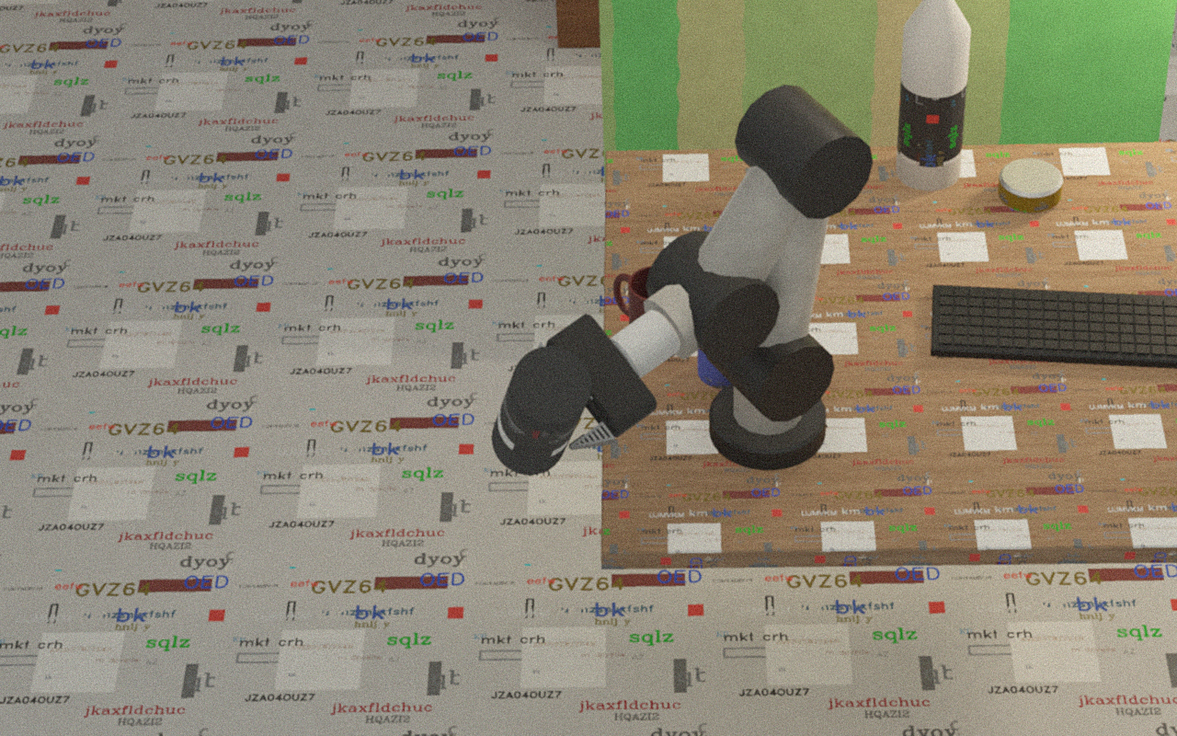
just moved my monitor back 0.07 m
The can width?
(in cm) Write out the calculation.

Distance ≈ 379.7 cm
Edge pixels: (999, 183), (1061, 188)
Size in the image = √((1061 − 999)² + (188 − 183)²) = 62 px
Focal length ≈ 2840 px
Physical size = distance × size in the image ÷ focal length = 379.7 × 62 ÷ 2840 = 8.3 cm
